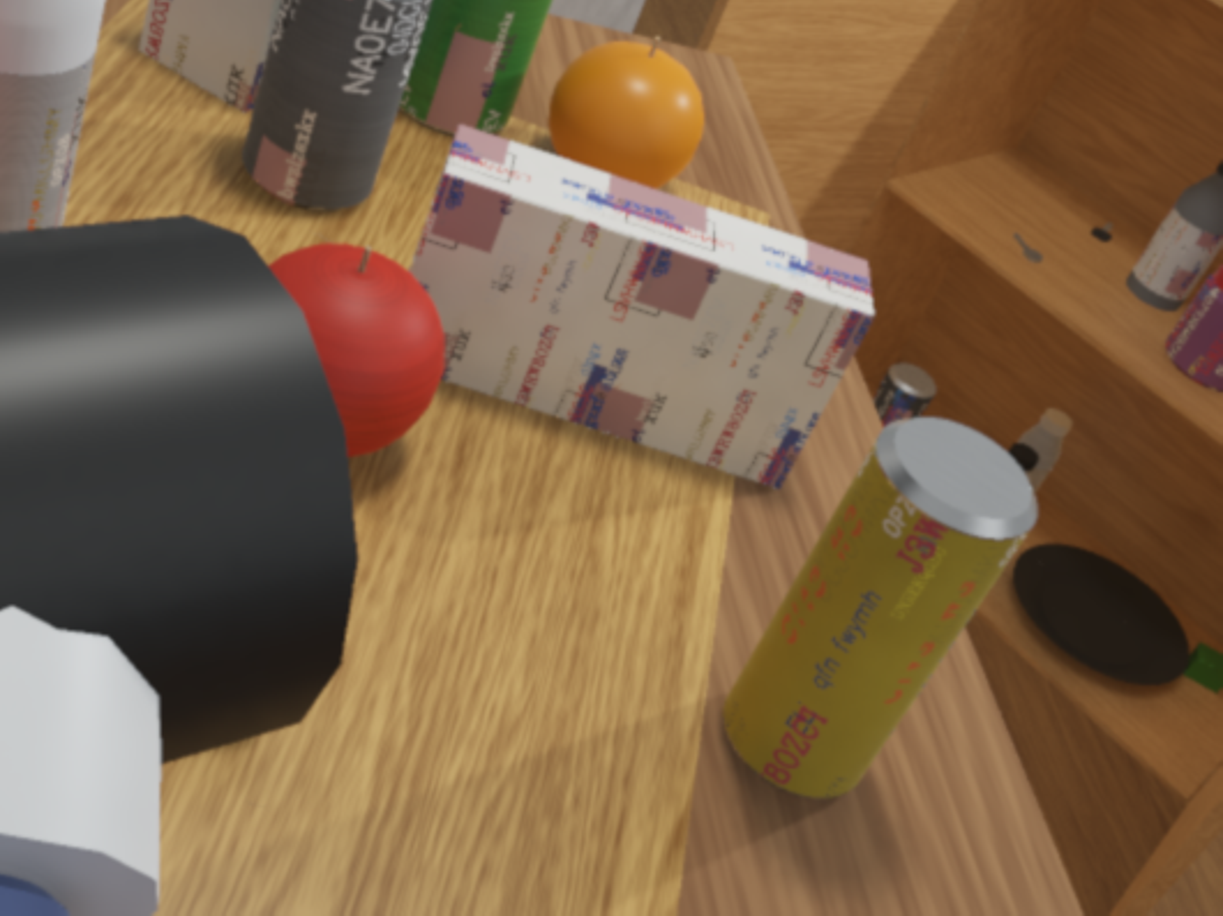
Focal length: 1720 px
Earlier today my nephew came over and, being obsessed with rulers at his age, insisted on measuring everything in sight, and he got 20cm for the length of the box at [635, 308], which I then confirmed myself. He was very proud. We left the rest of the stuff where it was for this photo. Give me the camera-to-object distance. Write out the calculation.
Real size ≈ 20.0 cm (given)
Edges: (418, 241), (839, 381)
Apparent size = √((839 - 418)² + (381 - 241)²) = 444 px
Distance from the camera = focal length · real size / apparent size = 1720 · 20.0 / 444 = 77.5 cm
